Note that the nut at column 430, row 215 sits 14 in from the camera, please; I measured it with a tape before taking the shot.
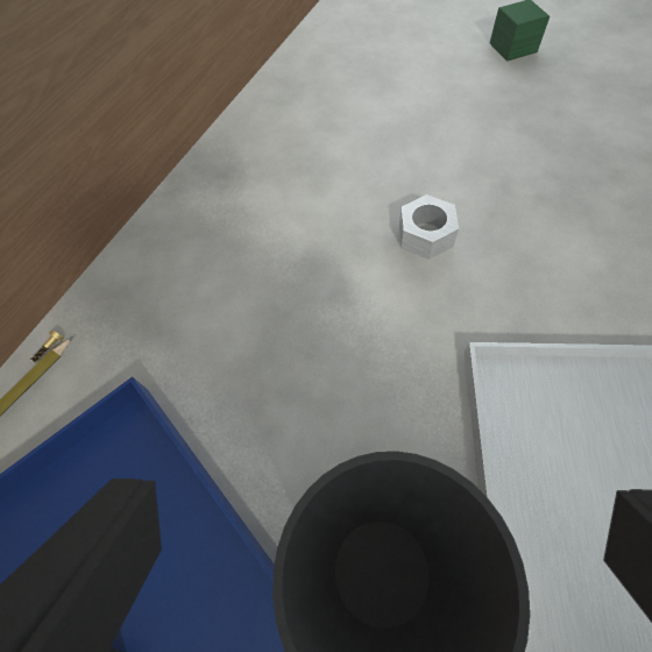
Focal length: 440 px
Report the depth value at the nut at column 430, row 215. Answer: 14 in
